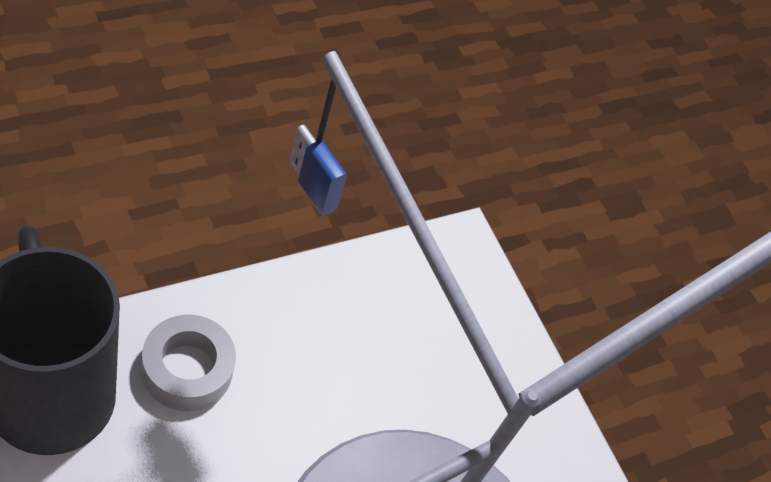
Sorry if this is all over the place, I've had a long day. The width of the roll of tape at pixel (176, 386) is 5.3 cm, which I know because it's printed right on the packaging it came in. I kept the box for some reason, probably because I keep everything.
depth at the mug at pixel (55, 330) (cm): 65.9
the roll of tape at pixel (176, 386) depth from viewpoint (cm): 65.6
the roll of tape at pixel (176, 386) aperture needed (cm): 5.3
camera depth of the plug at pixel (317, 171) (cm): 54.4
